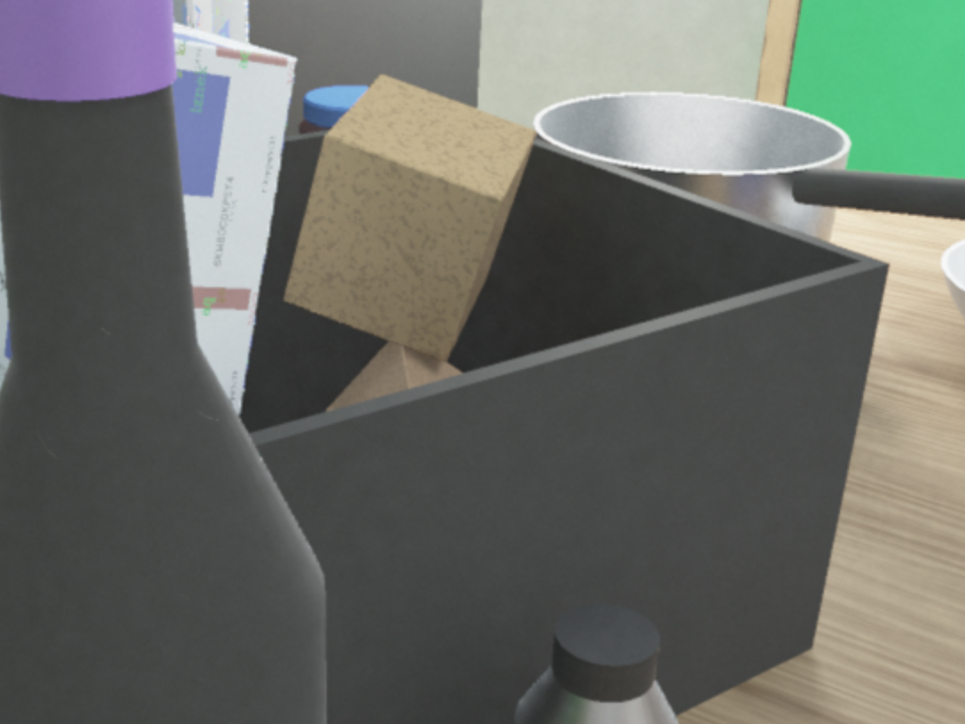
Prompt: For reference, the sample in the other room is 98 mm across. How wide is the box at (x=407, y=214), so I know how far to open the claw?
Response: 73 mm.

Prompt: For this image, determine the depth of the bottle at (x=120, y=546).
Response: 221 mm.

